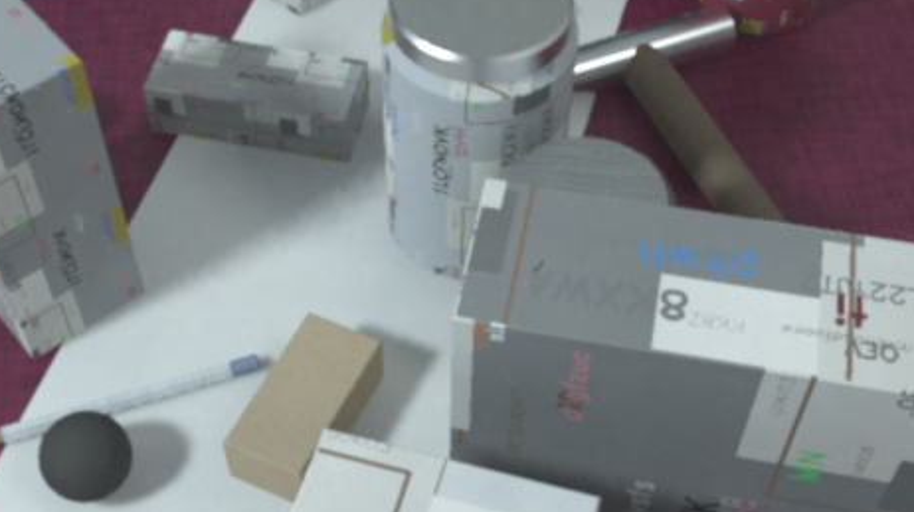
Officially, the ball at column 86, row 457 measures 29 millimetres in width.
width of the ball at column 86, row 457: 29 millimetres
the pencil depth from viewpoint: 486 millimetres
